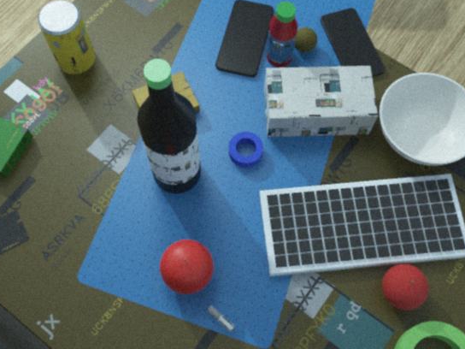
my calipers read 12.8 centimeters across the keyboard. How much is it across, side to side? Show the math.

Actual span ≈ 12.8 cm, as given
There's nothing to calculate: the width is 12.8 cm.
